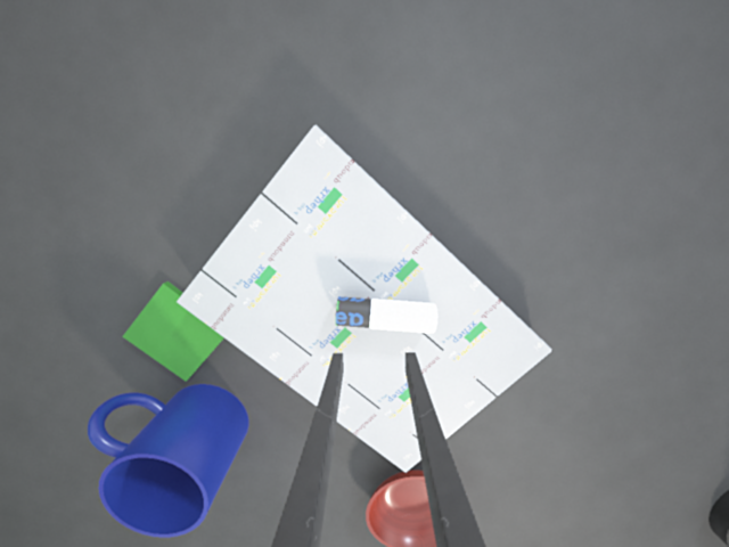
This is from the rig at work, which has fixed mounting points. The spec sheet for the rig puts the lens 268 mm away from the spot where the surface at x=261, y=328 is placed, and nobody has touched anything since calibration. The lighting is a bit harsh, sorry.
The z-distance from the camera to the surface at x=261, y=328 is 268 mm.
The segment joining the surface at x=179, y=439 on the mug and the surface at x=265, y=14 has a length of 352 mm.
